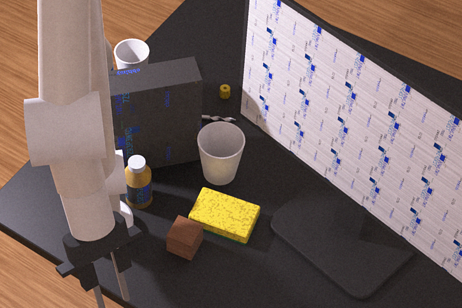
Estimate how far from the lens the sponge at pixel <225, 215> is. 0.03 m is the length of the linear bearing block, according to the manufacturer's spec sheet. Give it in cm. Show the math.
True span ≈ 11.2 cm
Opposite edges: (194, 205), (254, 226)
Span in pixels = √((254 - 194)² + (226 - 205)²) = 64 px
Focal length ≈ 860 px
Distance from the camera = focal length × true span / span in pixels = 860 × 11.2 / 64 = 150.5 cm
